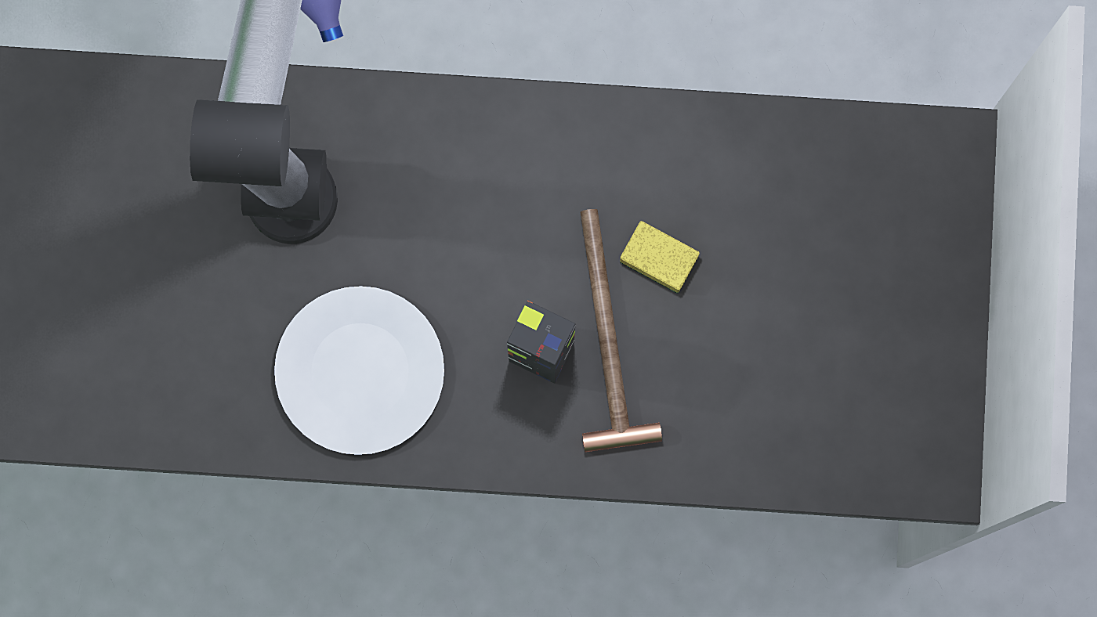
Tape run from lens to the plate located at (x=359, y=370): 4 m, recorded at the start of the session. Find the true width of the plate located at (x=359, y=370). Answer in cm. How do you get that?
Distance from the camera = 400.0 cm (your figure)
Endpoints: (299, 430), (418, 311)
Span in pixels = √((418 - 299)² + (430 - 311)²) = 168 px
Focal length ≈ 2800 px
Real span = distance from the camera · span in pixels / focal length = 400.0 · 168 / 2800 = 24.0 cm
